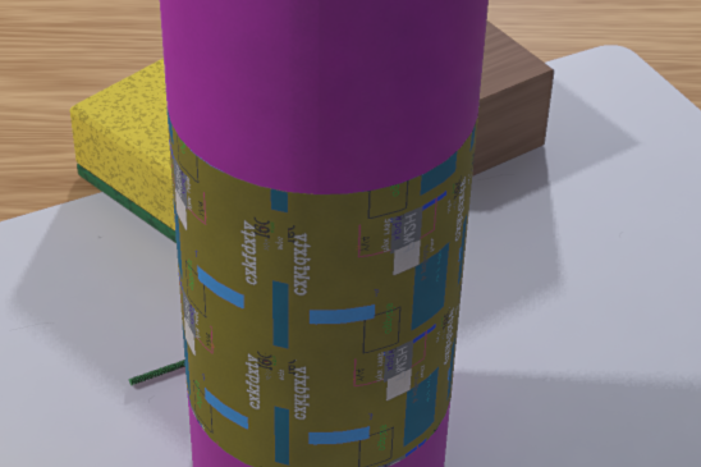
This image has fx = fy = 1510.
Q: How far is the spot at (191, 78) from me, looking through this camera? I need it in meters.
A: Approximately 0.389 m.
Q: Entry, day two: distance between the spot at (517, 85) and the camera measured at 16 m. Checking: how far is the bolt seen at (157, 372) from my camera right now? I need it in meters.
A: Approximately 0.552 m.
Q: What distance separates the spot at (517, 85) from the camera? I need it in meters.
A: I think there's been a mix-up: it looks like 0.63 m, not 16 m.
